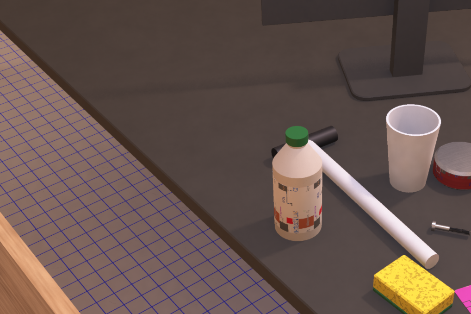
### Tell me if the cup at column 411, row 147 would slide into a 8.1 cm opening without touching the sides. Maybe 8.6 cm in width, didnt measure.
Yes.

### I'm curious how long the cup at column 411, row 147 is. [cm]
13.1

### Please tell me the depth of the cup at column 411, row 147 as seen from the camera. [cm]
117.6

